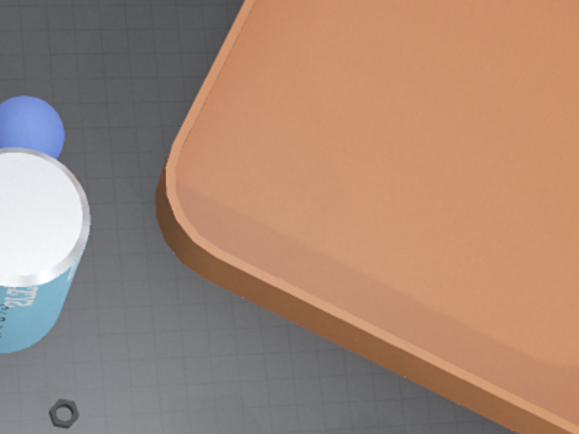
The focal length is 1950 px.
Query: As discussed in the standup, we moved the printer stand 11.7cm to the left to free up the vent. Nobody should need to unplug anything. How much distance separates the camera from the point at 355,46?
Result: 106.1cm
